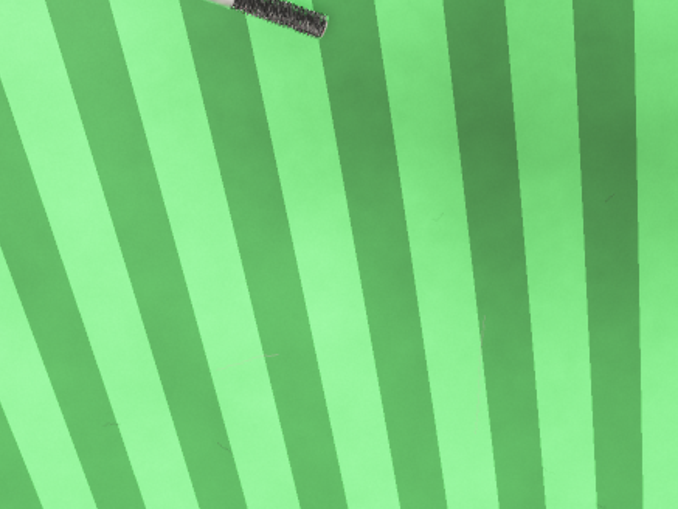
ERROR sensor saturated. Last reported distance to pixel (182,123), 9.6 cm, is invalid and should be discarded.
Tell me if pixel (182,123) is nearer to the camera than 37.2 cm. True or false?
True.
